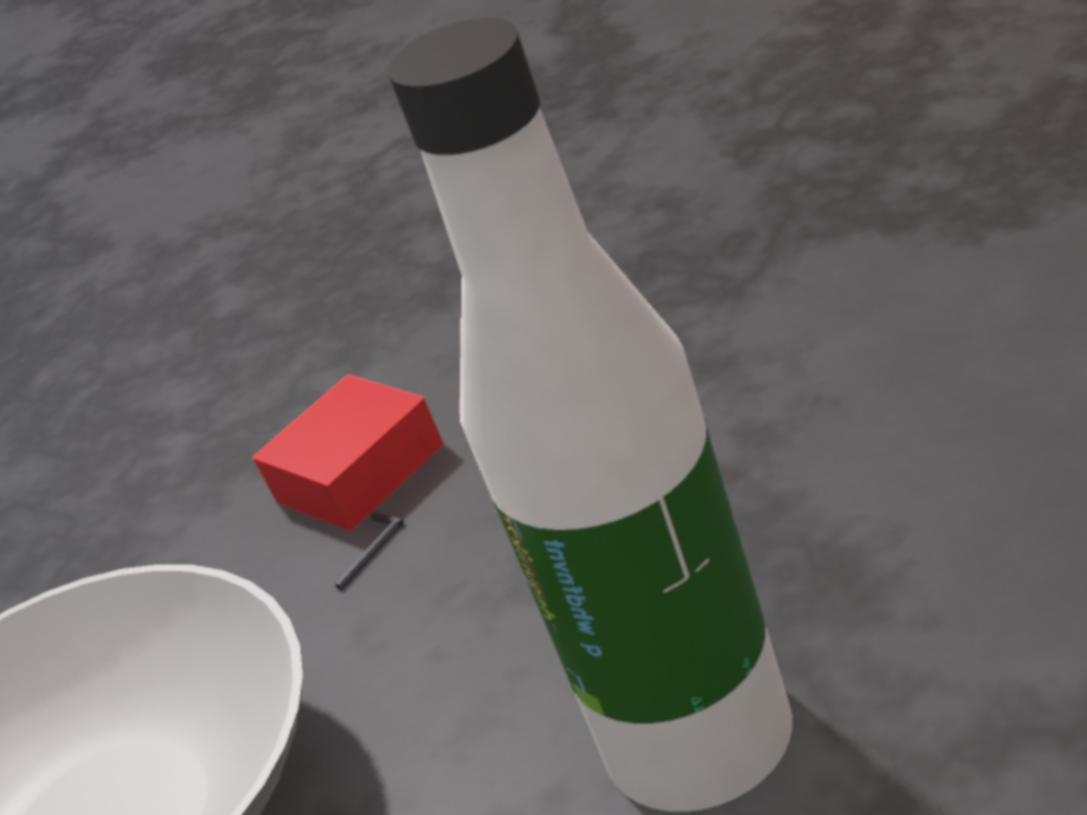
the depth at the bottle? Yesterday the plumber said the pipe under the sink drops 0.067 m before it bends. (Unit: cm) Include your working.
Physical size ≈ 5.8 cm
Edges: (472, 452), (691, 379)
Size in pixels = √((691 - 472)² + (452 - 379)²) = 231 px
Focal length ≈ 1640 px
Depth = focal length × physical size / size in pixels = 1640 × 5.8 / 231 = 41.2 cm
